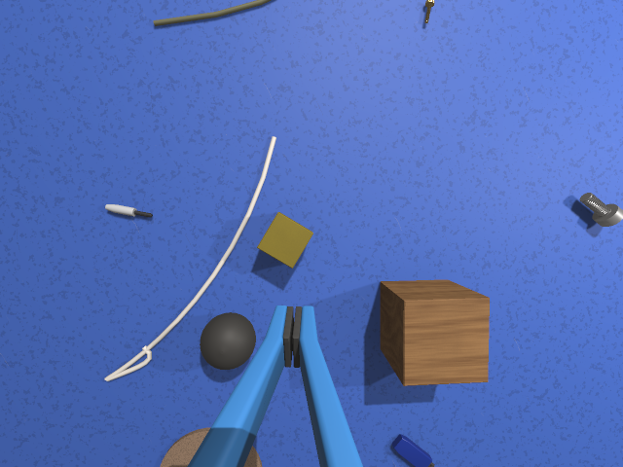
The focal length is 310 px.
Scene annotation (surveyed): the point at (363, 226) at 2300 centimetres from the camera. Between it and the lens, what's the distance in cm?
That 2300 centimetres doesn't fit this picture. I'd estimate 26.4 centimetres.
